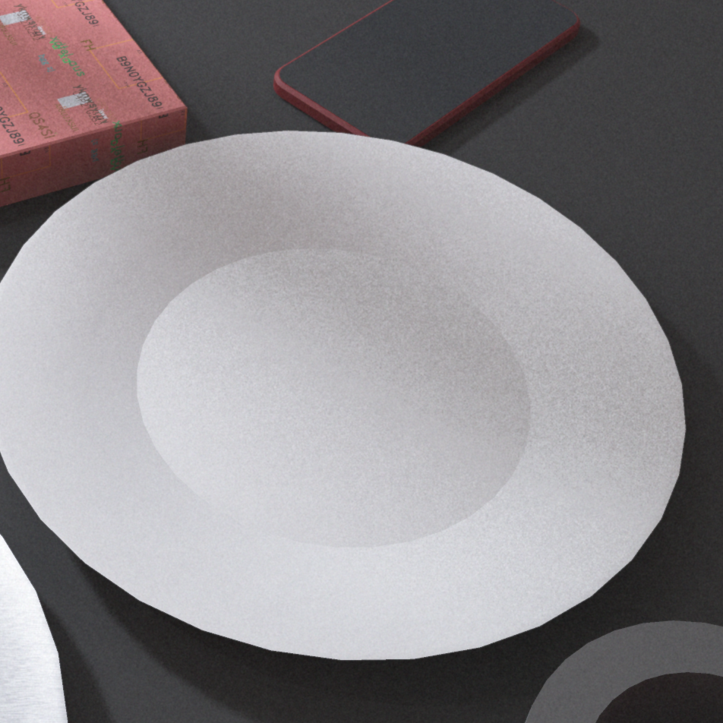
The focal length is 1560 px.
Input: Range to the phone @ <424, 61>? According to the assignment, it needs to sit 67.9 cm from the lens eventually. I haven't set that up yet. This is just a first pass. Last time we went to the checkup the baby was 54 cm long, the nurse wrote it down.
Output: 70.3 cm
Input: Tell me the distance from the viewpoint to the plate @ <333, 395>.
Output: 56.6 cm
